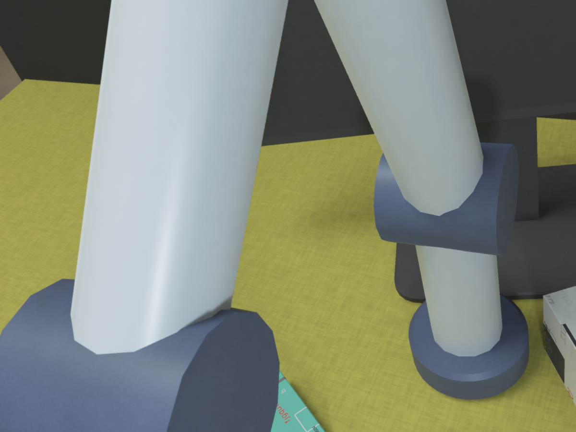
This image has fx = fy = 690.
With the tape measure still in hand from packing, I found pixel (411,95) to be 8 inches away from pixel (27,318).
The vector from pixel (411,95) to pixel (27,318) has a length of 8 inches.
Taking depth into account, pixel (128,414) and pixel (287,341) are 17.5 inches apart.
